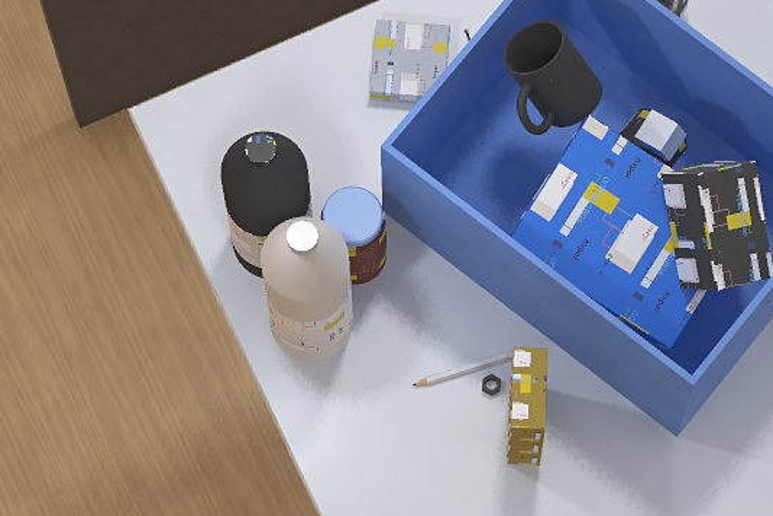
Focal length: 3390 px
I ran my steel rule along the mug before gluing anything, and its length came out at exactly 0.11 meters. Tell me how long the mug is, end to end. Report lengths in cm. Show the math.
Real size = 11.0 cm (given)
There's nothing to calculate: the length is 11.0 cm.
